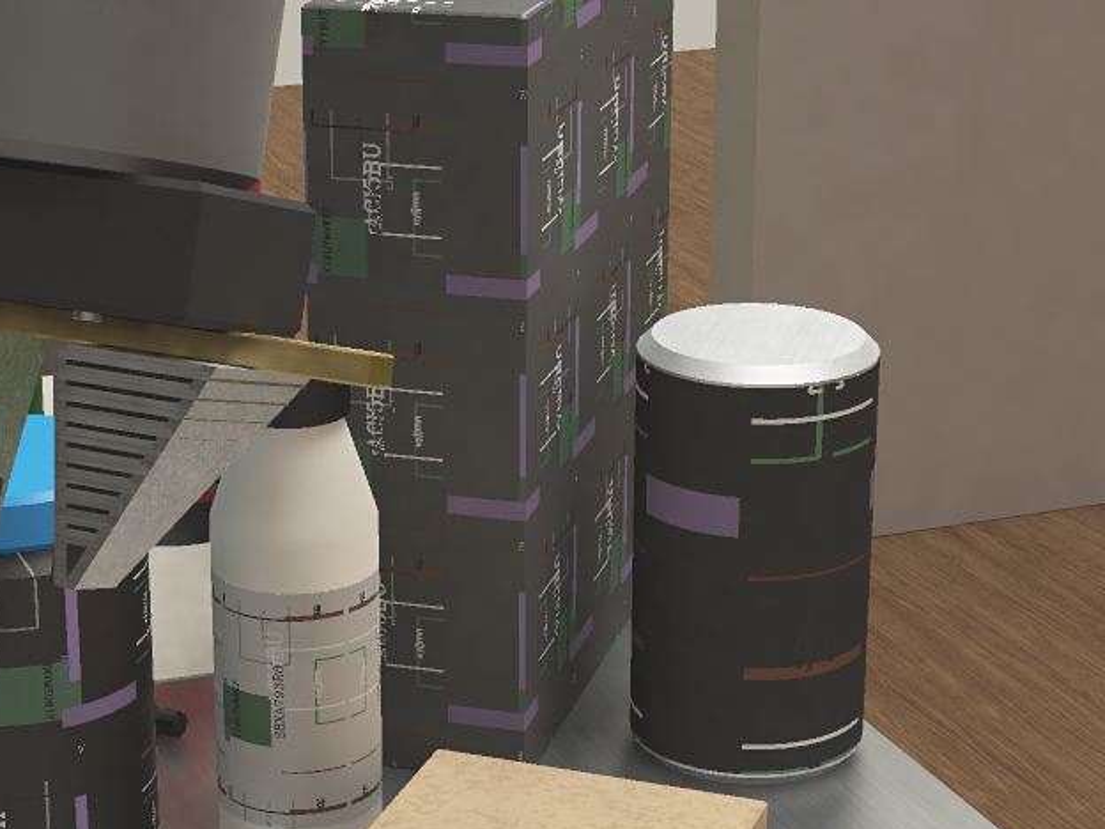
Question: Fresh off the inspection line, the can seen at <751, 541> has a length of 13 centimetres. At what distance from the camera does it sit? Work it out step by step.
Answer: True span ≈ 13.0 cm (as stated)
Opposite edges: (749, 784), (759, 304)
Apparent span = √((759 − 749)² + (784 − 304)²) = 480 px
Focal length ≈ 2920 px
Distance = focal length × true span / apparent span = 2920 × 13.0 / 480 = 79.1 cm
